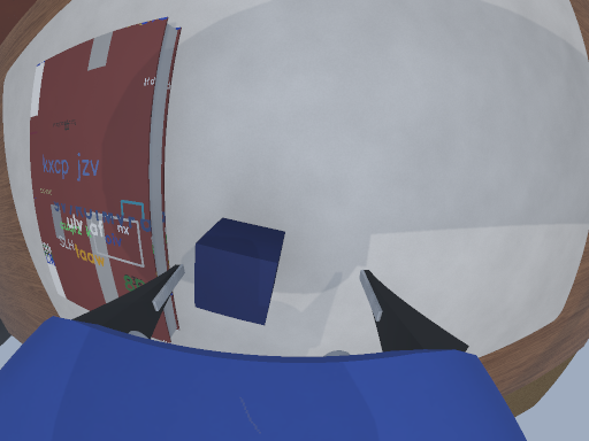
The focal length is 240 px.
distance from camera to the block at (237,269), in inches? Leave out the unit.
3.5

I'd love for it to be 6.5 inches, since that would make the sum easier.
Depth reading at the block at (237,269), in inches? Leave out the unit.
3.5

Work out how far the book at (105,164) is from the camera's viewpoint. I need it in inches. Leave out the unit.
3.8

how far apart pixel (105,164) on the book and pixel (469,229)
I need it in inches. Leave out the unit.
7.7

